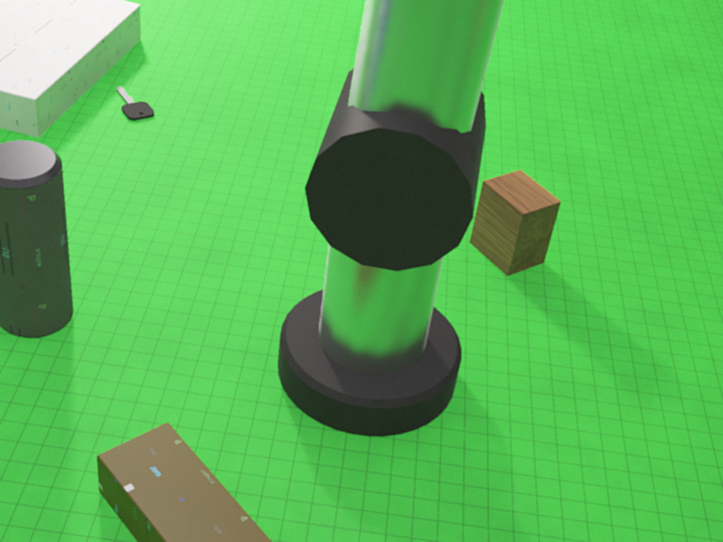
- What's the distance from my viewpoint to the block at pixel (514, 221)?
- 83.3 cm
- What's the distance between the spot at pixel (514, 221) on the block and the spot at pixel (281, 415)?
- 25 cm
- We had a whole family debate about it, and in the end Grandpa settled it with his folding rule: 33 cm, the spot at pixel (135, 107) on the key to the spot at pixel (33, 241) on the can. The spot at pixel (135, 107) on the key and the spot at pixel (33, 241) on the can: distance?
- 33 cm
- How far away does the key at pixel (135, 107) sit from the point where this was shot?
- 99.2 cm
